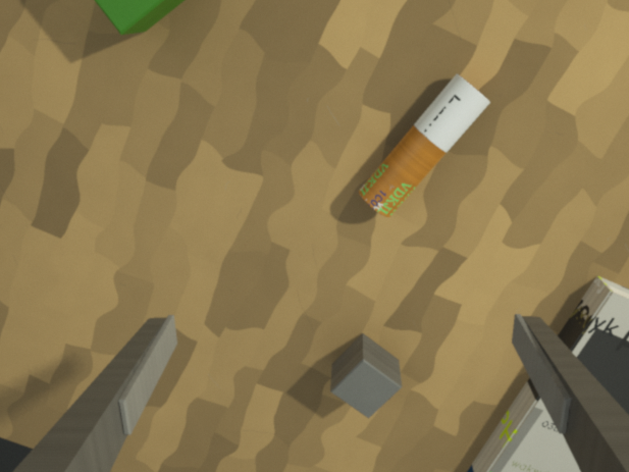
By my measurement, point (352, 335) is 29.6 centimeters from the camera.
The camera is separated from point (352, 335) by 29.6 centimeters.
